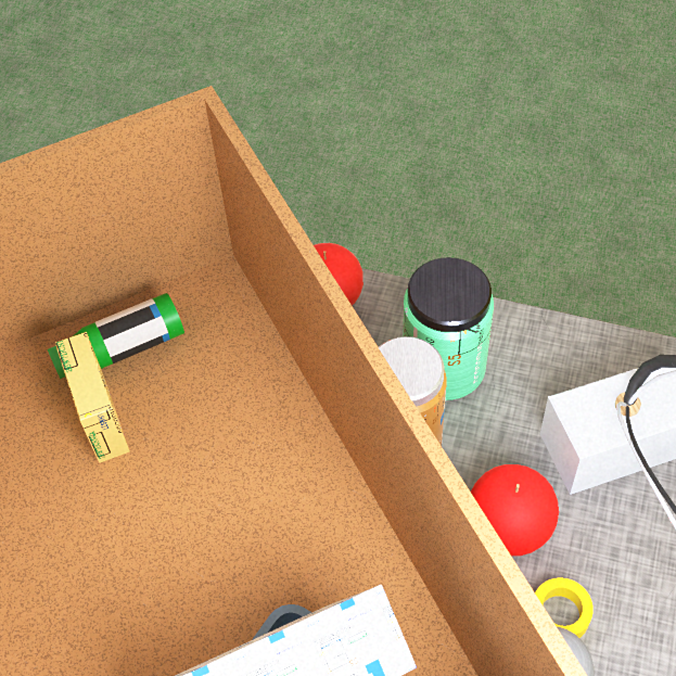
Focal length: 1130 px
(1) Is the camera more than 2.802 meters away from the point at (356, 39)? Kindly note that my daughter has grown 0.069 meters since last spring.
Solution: no
